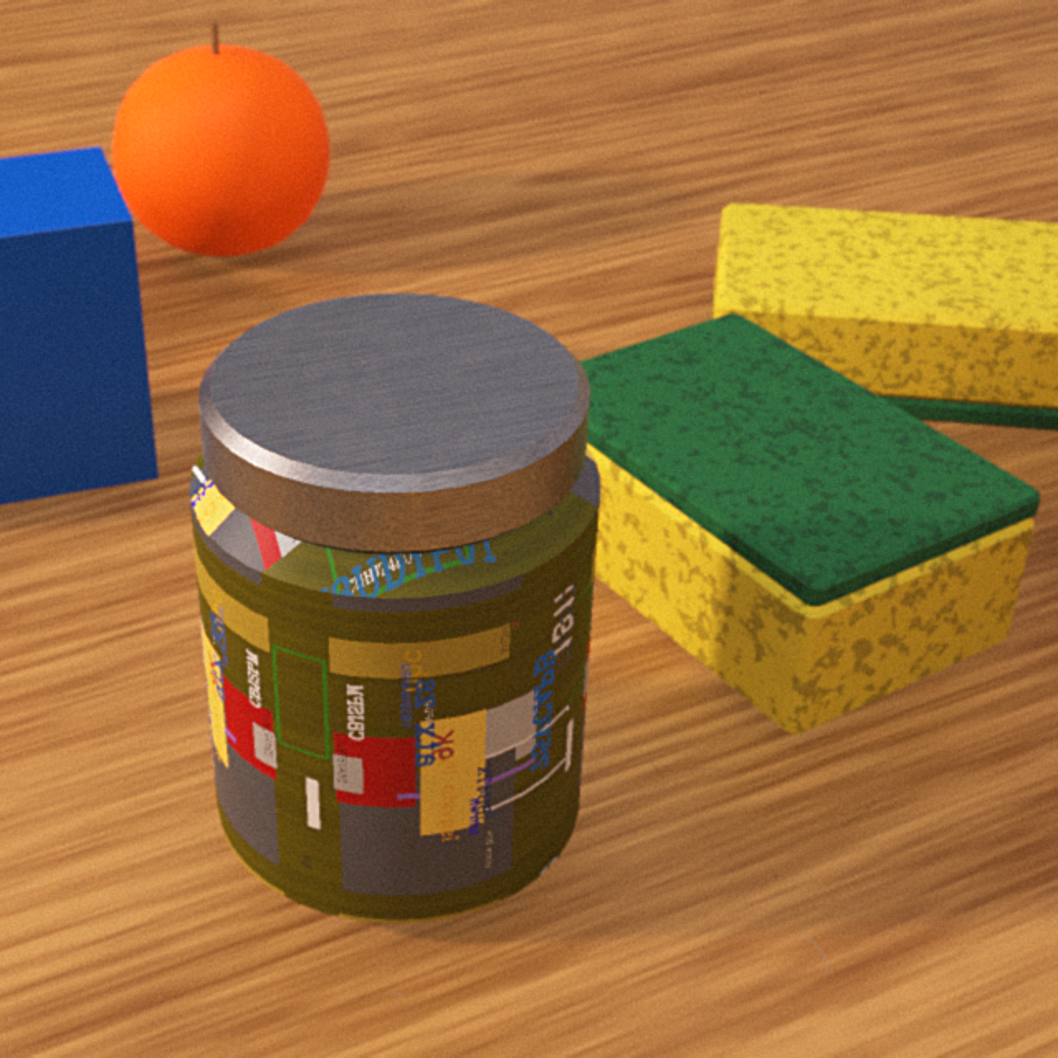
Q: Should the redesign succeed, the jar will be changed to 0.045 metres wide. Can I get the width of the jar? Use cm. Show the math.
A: Distance ≈ 30.4 cm
Edge pixels: (200, 608), (592, 608)
Size in the image = 592 − 200 = 392 px
Focal length ≈ 1760 px
Real size = distance × size in the image / focal length = 30.4 × 392 / 1760 = 6.8 cm
